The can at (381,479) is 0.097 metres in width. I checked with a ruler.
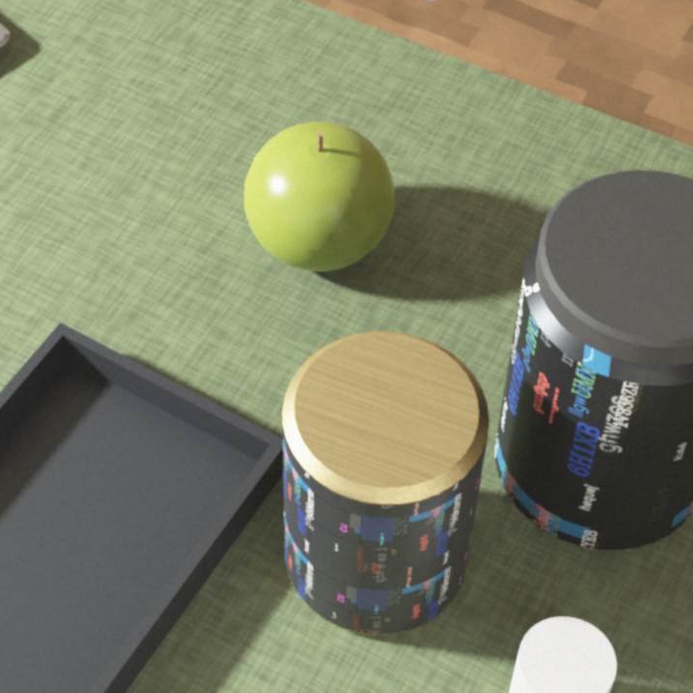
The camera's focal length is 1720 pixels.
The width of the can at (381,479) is 0.097 metres.
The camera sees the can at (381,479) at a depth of 0.822 metres.
